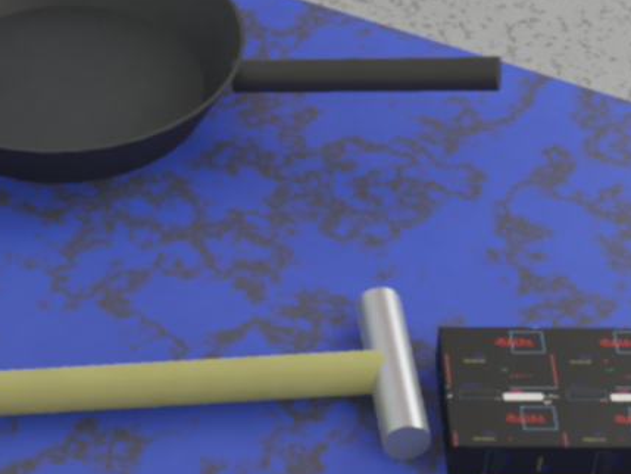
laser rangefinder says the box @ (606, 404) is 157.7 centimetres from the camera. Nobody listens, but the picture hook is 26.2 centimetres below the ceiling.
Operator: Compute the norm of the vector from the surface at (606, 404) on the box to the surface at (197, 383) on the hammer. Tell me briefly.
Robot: I get 31.5 centimetres.
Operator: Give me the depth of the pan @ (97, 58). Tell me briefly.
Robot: It's 193.8 centimetres away.
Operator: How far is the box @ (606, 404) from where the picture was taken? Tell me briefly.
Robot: 157.7 centimetres.
